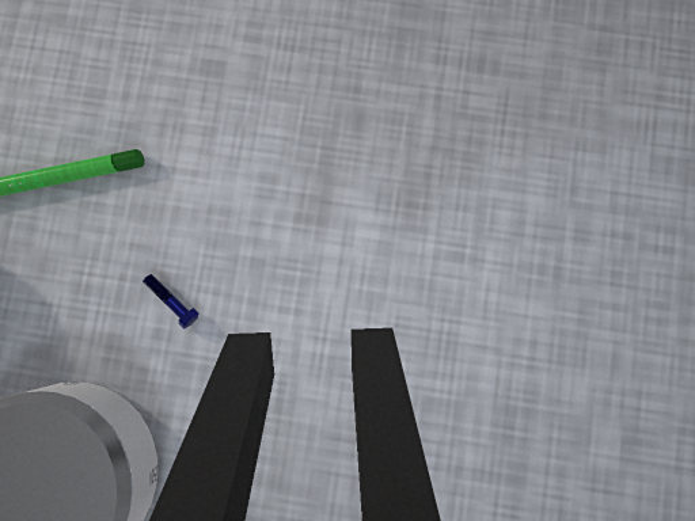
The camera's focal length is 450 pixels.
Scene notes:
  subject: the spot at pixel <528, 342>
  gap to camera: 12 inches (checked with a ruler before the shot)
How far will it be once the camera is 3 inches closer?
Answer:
9 inches
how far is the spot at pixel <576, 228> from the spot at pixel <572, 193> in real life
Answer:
1 inch
